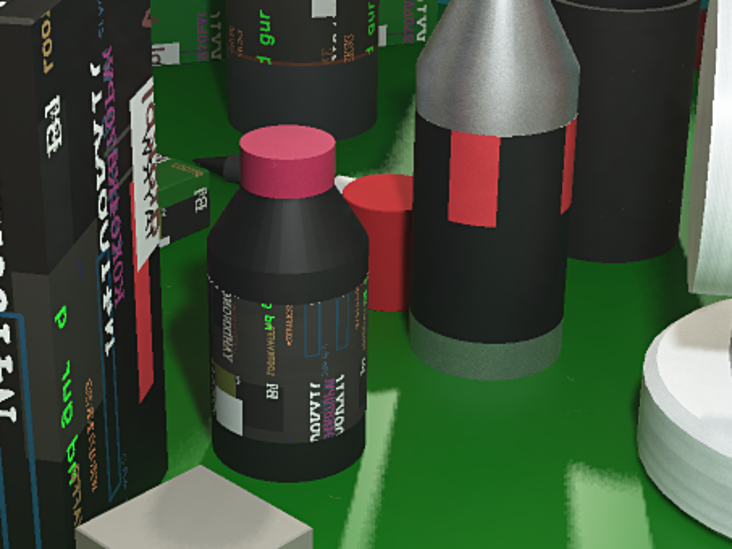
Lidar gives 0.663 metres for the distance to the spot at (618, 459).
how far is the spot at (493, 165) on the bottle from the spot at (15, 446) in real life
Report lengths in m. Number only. 0.24
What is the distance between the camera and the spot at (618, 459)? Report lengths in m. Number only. 0.663
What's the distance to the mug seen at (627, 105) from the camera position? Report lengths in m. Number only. 0.789
